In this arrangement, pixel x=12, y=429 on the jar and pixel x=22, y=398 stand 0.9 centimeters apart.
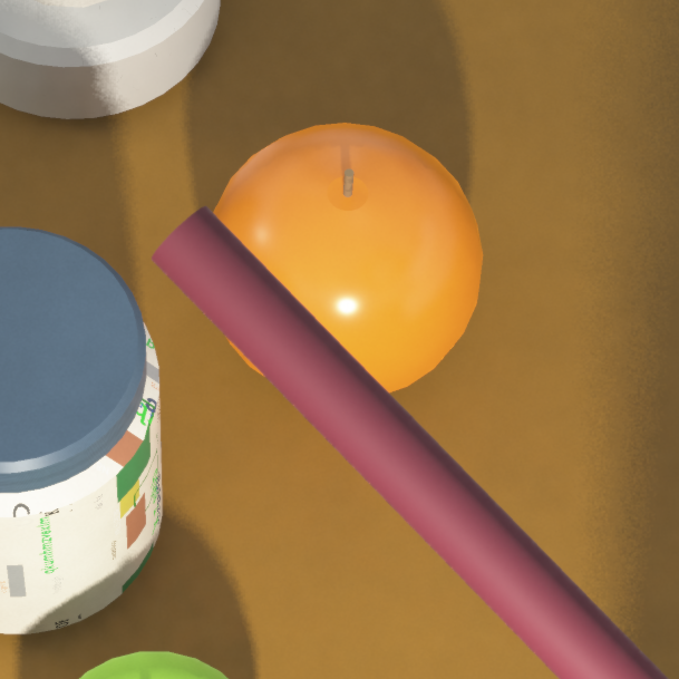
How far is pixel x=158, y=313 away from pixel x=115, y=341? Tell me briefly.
Straight line: 11.5 centimeters.
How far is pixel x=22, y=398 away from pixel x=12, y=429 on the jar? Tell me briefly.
Using the given value, 0.9 centimeters.
